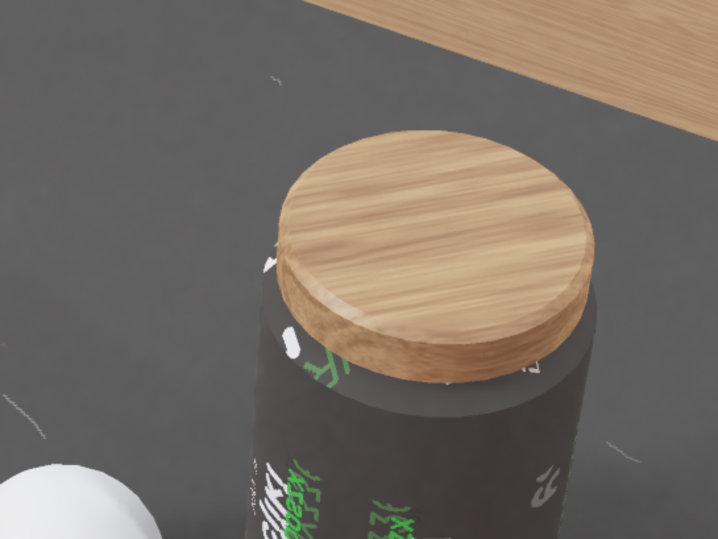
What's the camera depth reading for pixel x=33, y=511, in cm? About 66.2 cm.
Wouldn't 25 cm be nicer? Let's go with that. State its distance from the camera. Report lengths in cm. About 66.2 cm.
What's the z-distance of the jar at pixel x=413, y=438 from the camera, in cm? About 59.9 cm.
